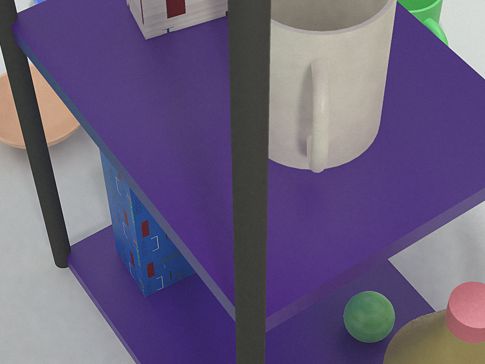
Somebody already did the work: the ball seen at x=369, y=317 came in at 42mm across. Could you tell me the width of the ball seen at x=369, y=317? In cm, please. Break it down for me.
True span = 4.2 cm, as given
So the width is 4.2 cm.
